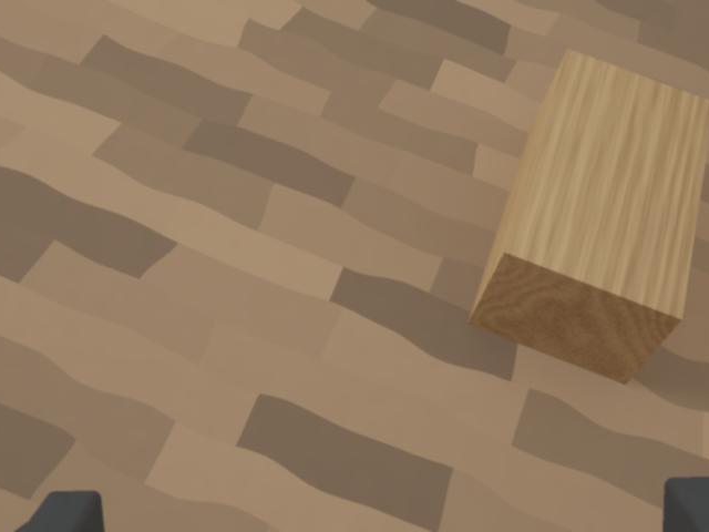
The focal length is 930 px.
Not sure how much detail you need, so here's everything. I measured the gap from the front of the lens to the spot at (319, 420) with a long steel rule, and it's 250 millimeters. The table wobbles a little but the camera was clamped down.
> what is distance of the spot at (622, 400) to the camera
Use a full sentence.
In camera coordinates, the spot at (622, 400) has a depth of 270 millimeters.
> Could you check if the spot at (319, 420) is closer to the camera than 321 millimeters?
Yep
